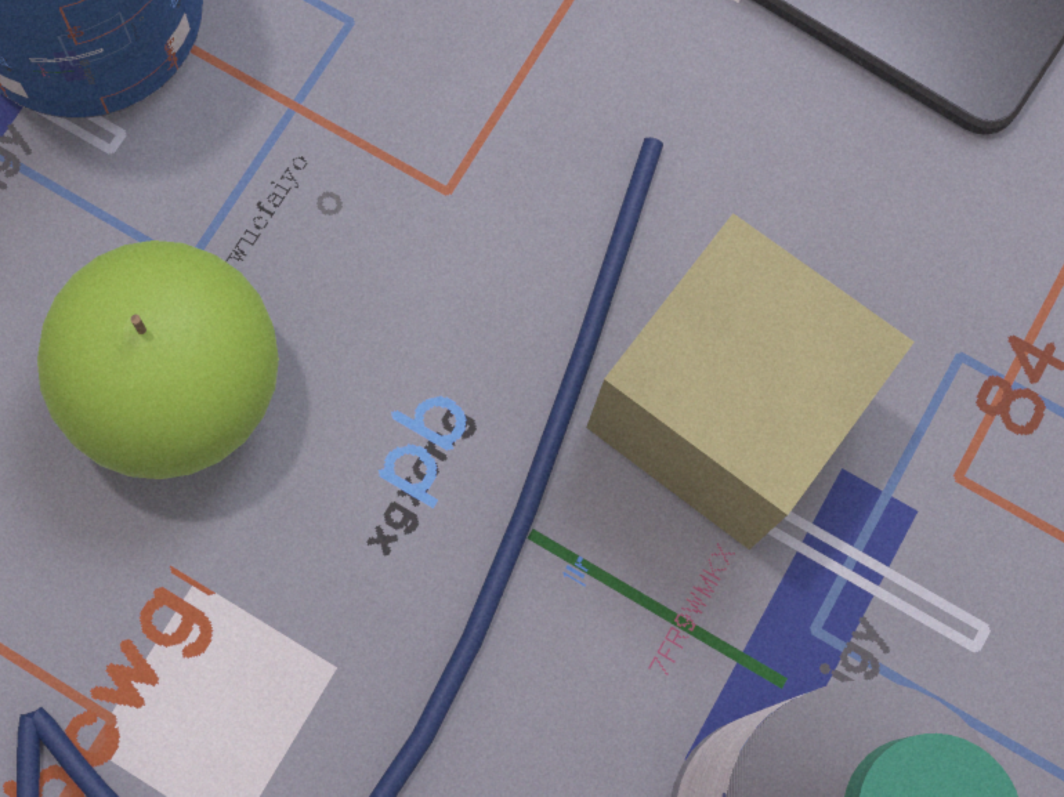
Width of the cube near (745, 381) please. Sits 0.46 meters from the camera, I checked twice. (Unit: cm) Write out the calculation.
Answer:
Distance from the camera = 46.0 cm (as stated)
Edge pixels: (655, 313), (835, 448)
Size in pixels = √((835 - 655)² + (448 - 313)²) = 225 px
Focal length ≈ 1780 px
True size = distance from the camera · size in pixels / focal length = 46.0 · 225 / 1780 = 5.8 cm
